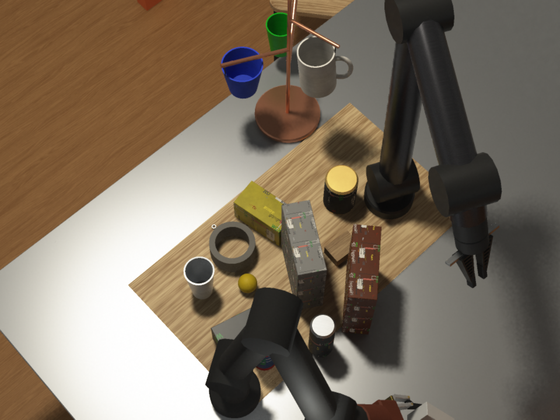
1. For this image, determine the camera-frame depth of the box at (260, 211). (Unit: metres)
Approx. 2.21 metres.
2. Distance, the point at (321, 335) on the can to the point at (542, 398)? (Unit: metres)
Approx. 0.5 metres.
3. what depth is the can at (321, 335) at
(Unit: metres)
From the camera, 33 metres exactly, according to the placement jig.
About 2.02 metres, going by the photo. Is 33 metres a typo?
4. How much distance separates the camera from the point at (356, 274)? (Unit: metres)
Approx. 1.99 metres.
